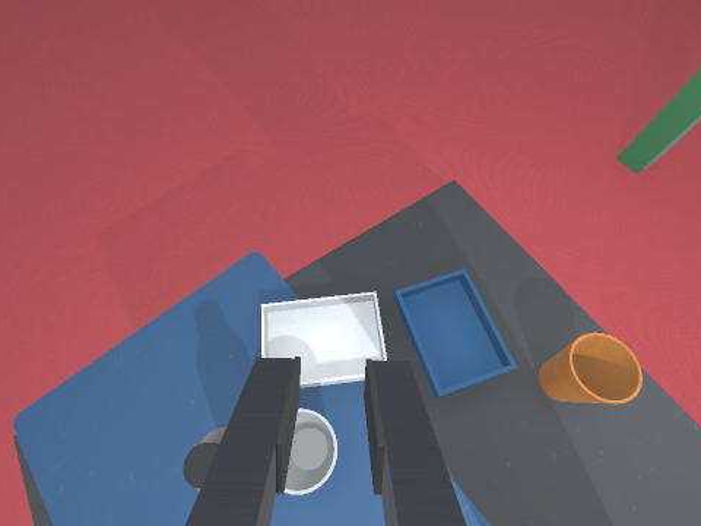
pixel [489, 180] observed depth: 159 cm
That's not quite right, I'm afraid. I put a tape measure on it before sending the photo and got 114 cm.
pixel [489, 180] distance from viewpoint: 114 cm
